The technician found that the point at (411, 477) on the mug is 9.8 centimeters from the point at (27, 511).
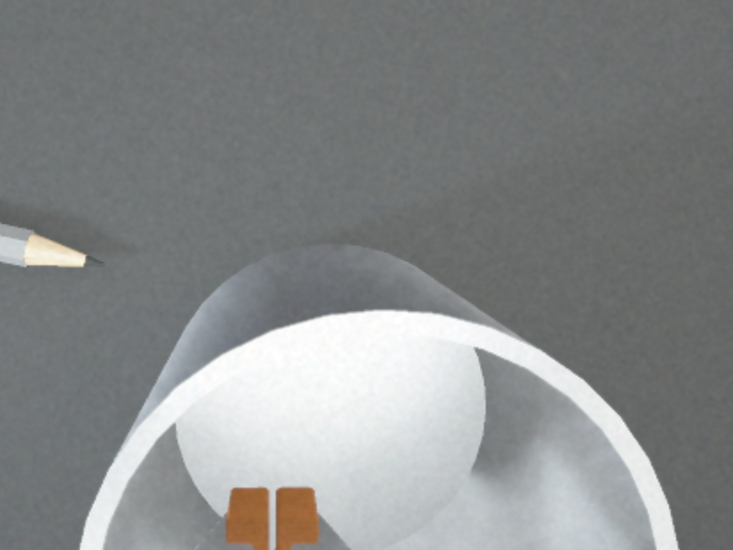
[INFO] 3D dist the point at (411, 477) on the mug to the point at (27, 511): 9.8 centimeters
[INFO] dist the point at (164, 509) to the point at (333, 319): 7.9 centimeters
